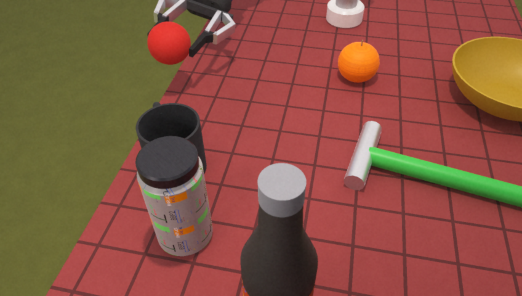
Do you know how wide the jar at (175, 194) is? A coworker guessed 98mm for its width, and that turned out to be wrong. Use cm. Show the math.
Depth ≈ 42.7 cm
Edges: (146, 205), (205, 186)
Size in the image = √((205 - 146)² + (205 - 186)²) = 62 px
Focal length ≈ 430 px
Physical size = depth · size in the image / focal length = 42.7 · 62 / 430 = 6.2 cm
